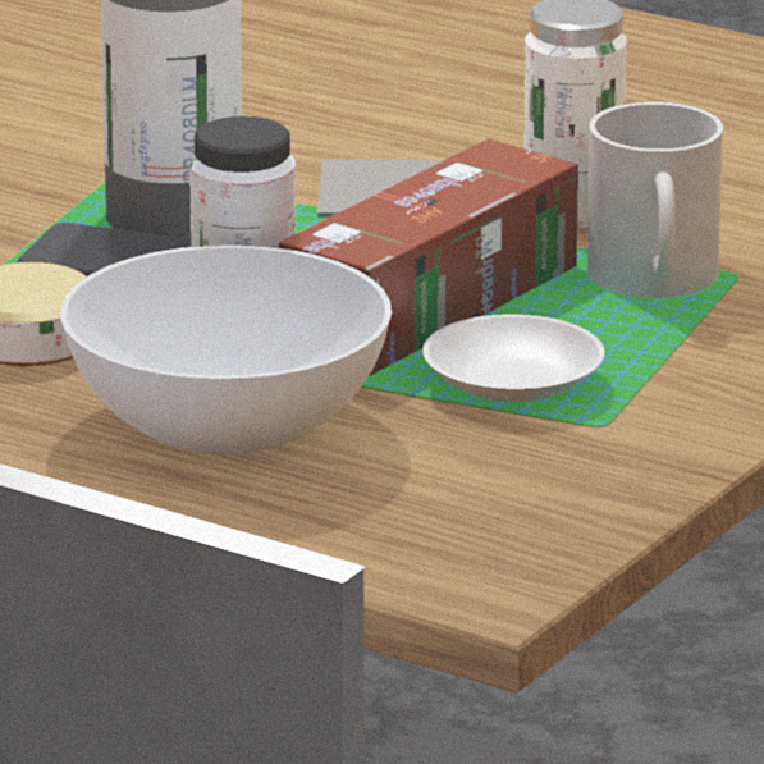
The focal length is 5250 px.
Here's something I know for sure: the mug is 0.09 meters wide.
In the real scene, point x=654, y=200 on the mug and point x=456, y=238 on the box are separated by 0.15 meters, point to point.
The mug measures 0.09 meters across.
